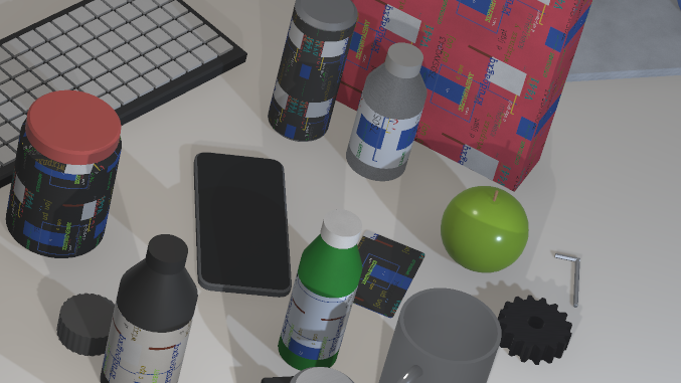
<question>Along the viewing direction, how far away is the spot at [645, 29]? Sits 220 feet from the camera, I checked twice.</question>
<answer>220 feet can't be right. It looks like about 9.1 feet.</answer>
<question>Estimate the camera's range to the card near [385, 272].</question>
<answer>8.1 feet</answer>
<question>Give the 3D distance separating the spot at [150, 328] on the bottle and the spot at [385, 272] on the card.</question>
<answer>0.9 feet</answer>
